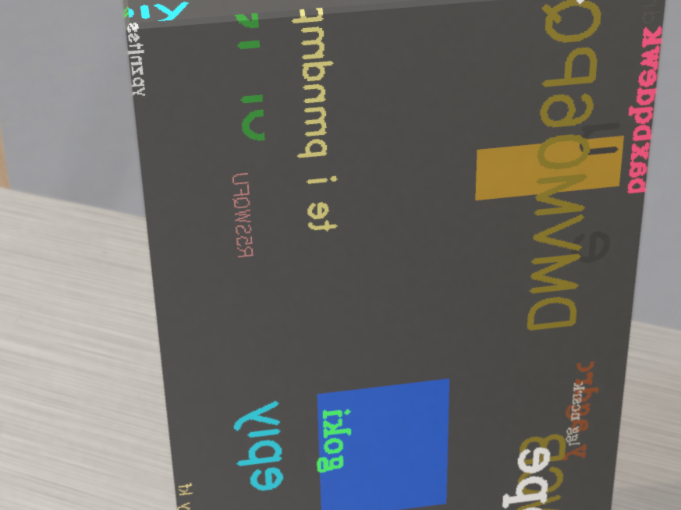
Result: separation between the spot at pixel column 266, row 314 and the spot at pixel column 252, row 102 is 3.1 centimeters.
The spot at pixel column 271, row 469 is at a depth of 19.6 centimeters.
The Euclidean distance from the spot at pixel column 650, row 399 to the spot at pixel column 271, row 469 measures 12.9 centimeters.
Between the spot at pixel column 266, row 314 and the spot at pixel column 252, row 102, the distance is 3.1 centimeters.
